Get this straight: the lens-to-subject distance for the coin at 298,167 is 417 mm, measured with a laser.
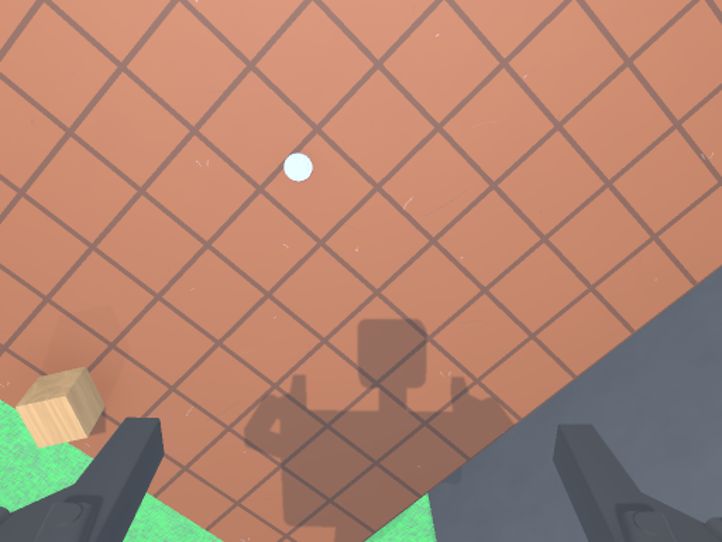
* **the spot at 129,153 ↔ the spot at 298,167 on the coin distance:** 114 mm
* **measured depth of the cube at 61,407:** 446 mm
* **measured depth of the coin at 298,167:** 417 mm
